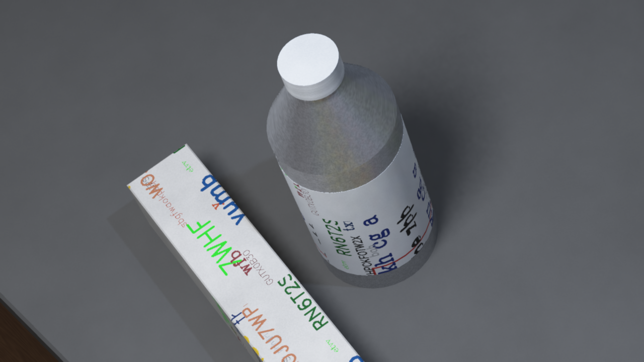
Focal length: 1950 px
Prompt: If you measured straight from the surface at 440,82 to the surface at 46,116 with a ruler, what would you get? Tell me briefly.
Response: Just about 23.7 centimetres.

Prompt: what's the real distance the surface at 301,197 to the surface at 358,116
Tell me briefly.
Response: Around 6.6 centimetres, point to point.

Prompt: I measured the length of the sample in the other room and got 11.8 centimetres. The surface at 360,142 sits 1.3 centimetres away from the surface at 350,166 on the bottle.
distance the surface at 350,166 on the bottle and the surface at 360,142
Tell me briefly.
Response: I get 1.3 centimetres.

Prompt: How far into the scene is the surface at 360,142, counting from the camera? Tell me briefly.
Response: It's 95.9 centimetres away.

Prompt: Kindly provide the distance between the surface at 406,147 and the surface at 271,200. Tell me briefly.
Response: Straight line: 13.6 centimetres.

